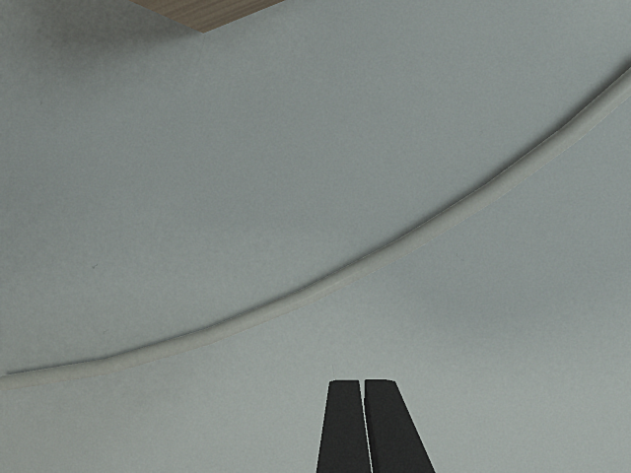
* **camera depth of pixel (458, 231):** 131 mm
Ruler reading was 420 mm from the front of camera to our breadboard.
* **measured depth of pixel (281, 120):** 125 mm
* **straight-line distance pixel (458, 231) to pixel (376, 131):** 38 mm
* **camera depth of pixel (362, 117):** 123 mm
